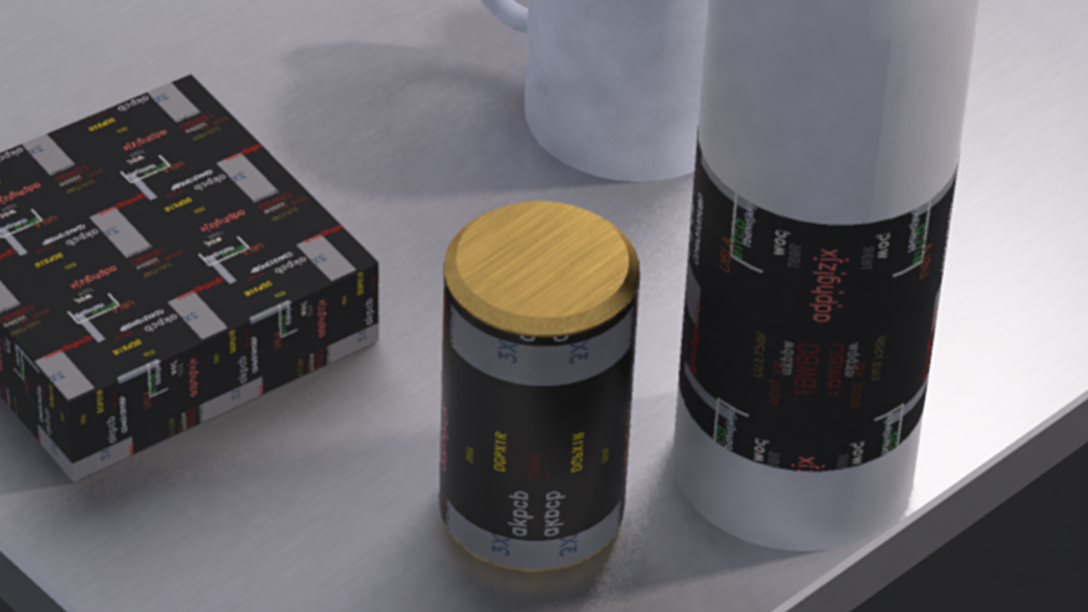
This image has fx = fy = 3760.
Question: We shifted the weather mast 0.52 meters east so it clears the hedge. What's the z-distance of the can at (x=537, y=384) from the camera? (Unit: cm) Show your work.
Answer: True size ≈ 6.4 cm
Edges: (442, 384), (631, 388)
Apparent size = sqrt((631 - 442)^2 + (388 - 384)^2) = 189 px
Depth = focal length * true size / apparent size = 3760 * 6.4 / 189 = 127.3 cm
